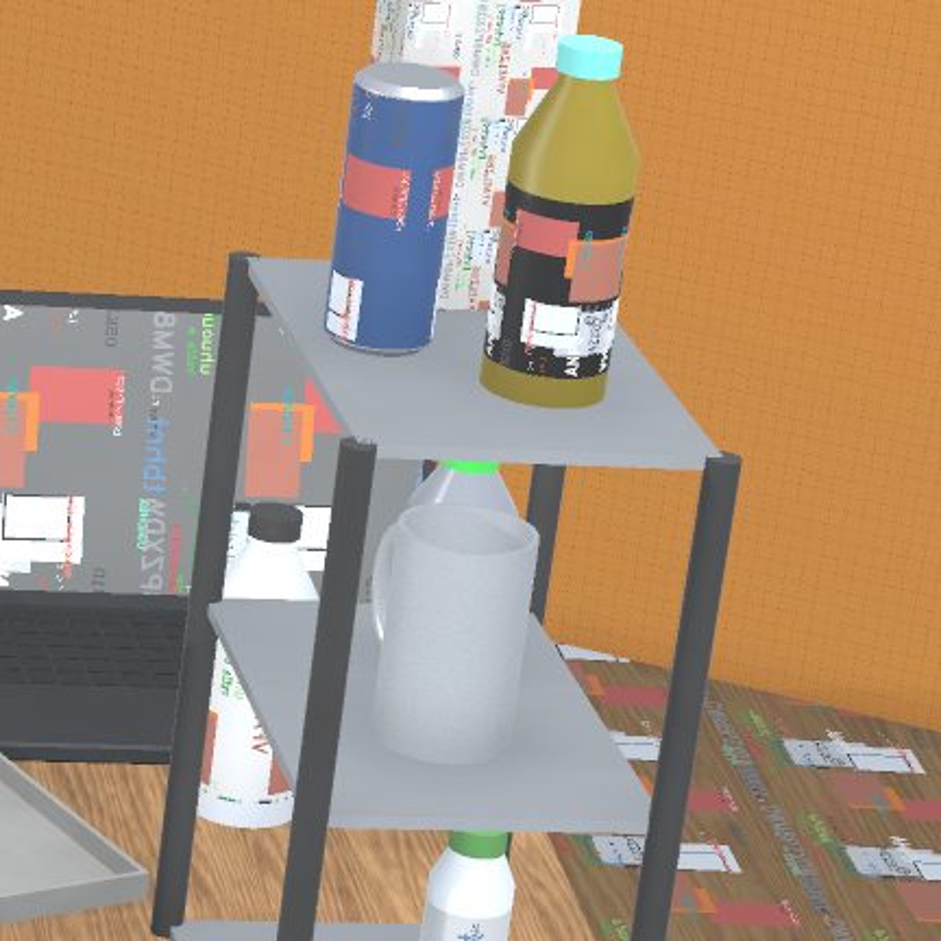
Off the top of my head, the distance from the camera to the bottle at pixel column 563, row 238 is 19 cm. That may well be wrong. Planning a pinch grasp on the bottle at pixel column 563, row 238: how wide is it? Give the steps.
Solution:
Depth ≈ 225.5 cm
Endpoints: (504, 212), (629, 230)
Apparent size = sqrt((629 - 504)^2 + (230 - 212)^2) = 126 px
Focal length ≈ 4820 px
Actual size = depth * apparent size / focal length = 225.5 * 126 / 4820 = 5.9 cm
